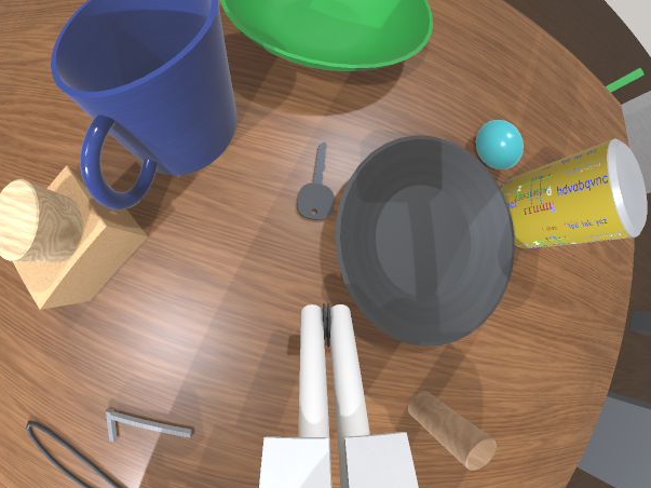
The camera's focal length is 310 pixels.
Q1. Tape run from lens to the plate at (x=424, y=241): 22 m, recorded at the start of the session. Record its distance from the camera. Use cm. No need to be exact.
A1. That 22 m doesn't fit this picture. I'd estimate 22 centimeters.

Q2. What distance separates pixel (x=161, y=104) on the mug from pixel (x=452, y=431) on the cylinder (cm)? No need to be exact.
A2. Around 23 centimeters.

